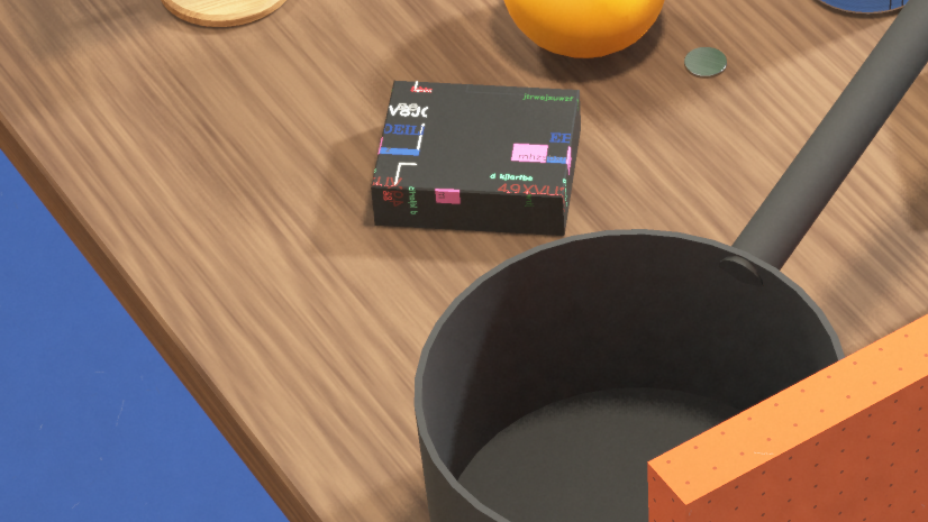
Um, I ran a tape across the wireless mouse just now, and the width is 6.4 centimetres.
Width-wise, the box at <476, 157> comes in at 9 centimetres.
